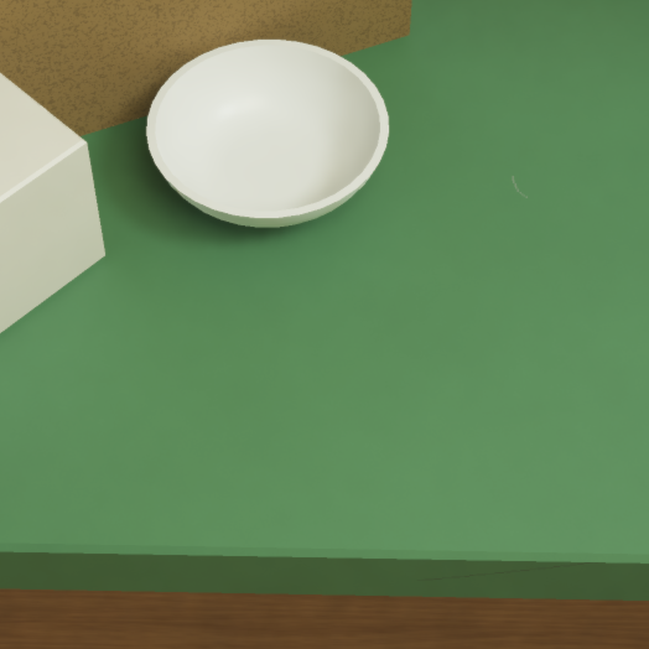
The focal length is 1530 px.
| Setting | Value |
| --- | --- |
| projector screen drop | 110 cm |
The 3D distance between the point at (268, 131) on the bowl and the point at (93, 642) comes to 90 cm.
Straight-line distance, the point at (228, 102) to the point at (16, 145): 11 cm.
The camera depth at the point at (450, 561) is 47 cm.
